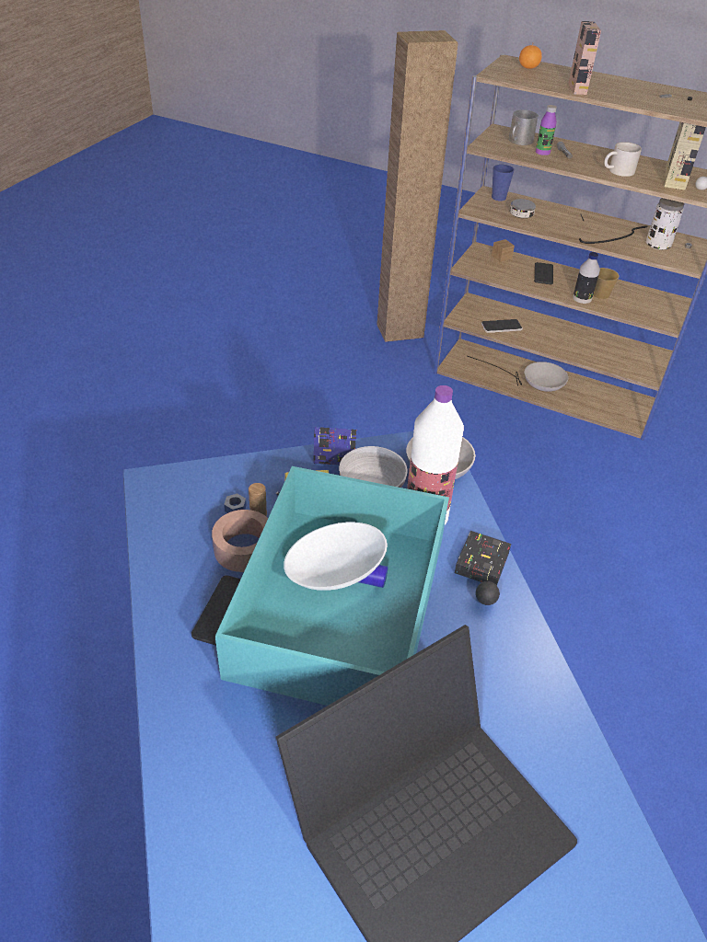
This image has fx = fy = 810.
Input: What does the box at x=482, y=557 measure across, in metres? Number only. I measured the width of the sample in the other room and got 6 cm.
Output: 0.08
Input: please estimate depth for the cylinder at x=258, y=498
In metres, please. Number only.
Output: 1.55
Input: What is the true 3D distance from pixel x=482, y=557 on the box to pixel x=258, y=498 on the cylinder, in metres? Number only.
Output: 0.44
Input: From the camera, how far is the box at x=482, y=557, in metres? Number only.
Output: 1.51
